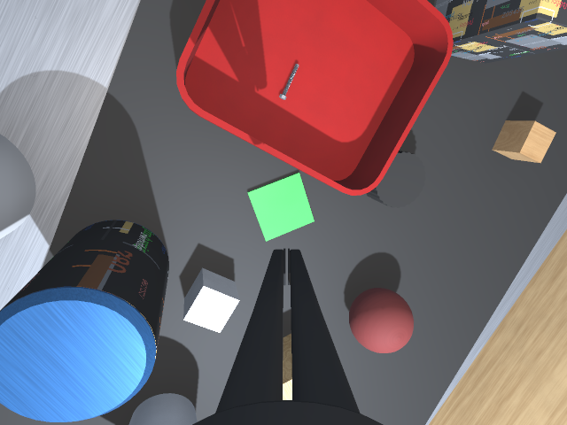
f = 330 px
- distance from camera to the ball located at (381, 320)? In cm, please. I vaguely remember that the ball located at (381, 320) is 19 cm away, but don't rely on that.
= 27.2
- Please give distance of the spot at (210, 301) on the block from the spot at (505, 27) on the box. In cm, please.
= 26.7
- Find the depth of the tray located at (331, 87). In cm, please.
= 25.4
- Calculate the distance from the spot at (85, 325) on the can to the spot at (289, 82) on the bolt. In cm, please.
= 19.8
